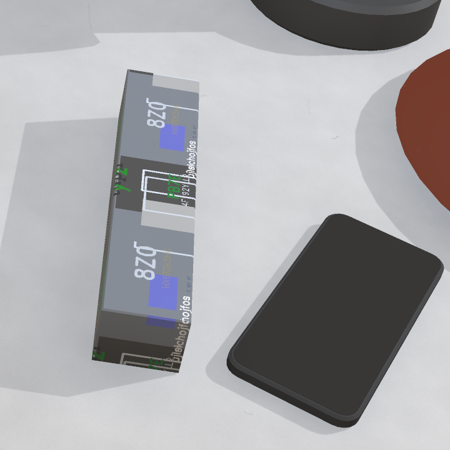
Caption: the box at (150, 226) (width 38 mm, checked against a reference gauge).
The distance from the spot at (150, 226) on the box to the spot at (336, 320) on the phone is 92 mm.
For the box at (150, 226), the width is 38 mm.
